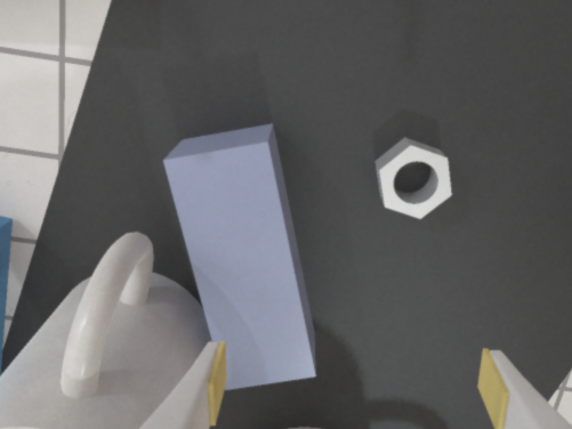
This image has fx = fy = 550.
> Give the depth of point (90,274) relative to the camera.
9.4 inches from the camera.
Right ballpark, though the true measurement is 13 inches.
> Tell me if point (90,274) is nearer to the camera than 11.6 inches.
no
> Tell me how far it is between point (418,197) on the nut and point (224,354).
I get 5.7 inches.
